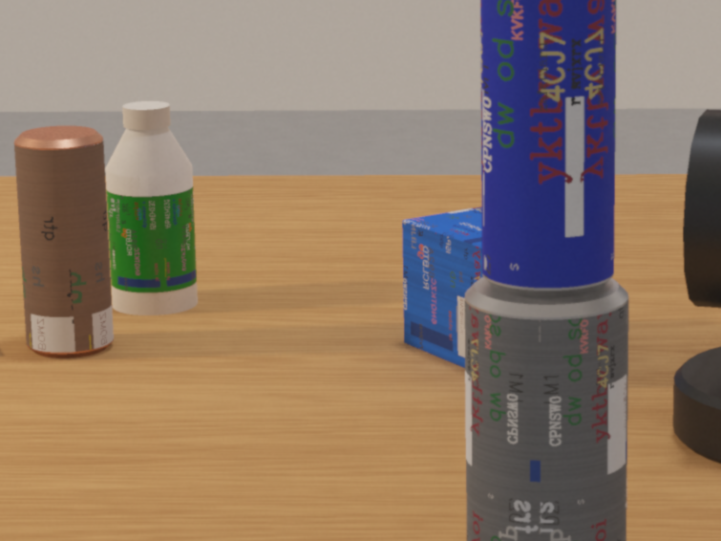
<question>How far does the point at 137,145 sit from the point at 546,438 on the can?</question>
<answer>60.9 cm</answer>
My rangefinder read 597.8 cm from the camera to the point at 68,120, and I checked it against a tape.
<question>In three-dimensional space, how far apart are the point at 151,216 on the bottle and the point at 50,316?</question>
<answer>11.6 cm</answer>
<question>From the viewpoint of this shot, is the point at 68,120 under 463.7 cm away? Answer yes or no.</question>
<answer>no</answer>
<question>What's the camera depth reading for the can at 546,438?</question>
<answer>89.2 cm</answer>
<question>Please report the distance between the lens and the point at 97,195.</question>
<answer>135.6 cm</answer>
